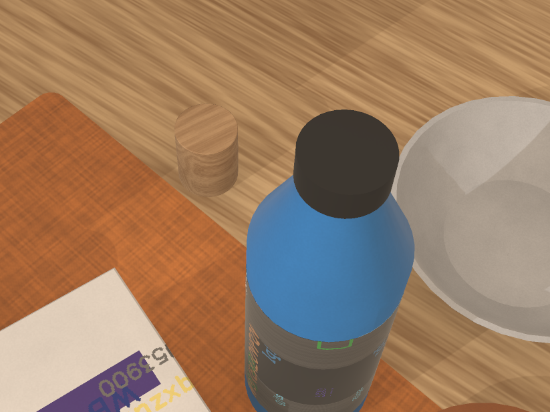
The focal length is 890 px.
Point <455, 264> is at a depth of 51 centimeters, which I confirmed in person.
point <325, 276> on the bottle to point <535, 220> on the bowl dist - 25 centimeters
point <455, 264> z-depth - 51 centimeters
